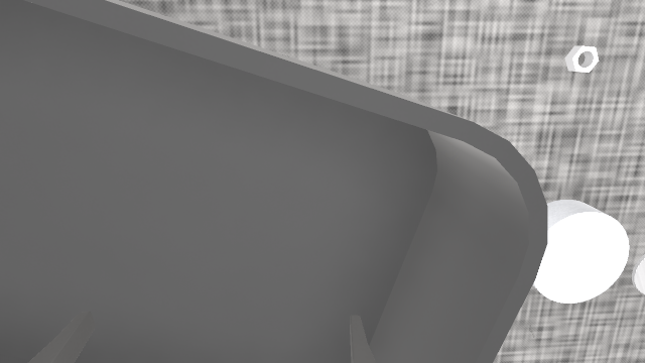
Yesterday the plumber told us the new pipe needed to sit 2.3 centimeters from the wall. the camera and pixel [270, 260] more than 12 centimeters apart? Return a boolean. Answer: True
